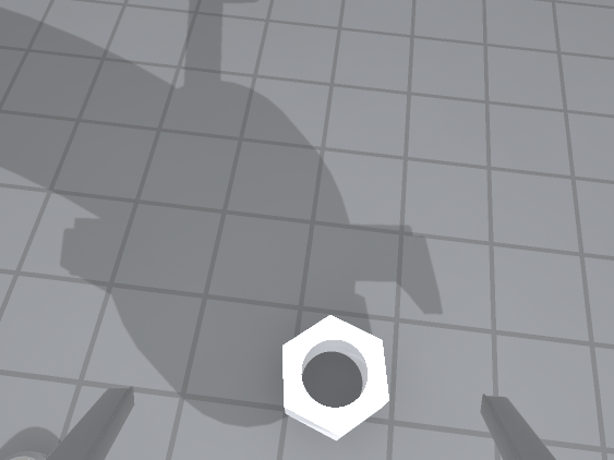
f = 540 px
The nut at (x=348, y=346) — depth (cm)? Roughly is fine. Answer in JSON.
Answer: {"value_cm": 18}
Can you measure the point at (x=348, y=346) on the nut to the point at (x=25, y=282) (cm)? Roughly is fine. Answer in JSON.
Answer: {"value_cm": 12}
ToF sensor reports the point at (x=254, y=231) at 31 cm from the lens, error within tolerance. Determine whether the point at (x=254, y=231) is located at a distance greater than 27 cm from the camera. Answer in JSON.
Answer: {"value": true}
